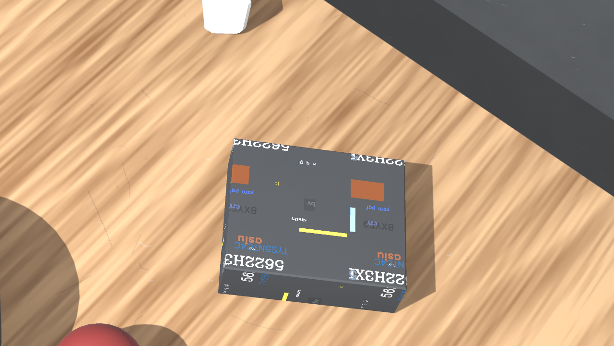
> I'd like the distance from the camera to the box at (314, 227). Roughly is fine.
62 centimetres
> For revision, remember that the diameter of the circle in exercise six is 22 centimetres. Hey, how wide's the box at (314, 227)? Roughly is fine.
9 centimetres
